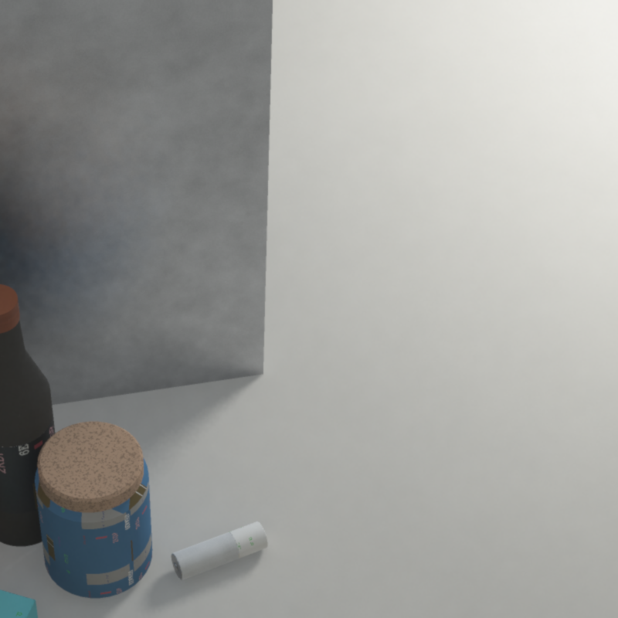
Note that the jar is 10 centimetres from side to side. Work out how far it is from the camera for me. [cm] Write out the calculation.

Real size ≈ 10.0 cm (from the question)
Edge pixels: (38, 512), (150, 507)
Size in the image = √((150 - 38)² + (512 - 507)²) = 112 px
Focal length ≈ 1680 px
Distance = focal length · real size / size in the image = 1680 · 10.0 / 112 = 150.0 cm
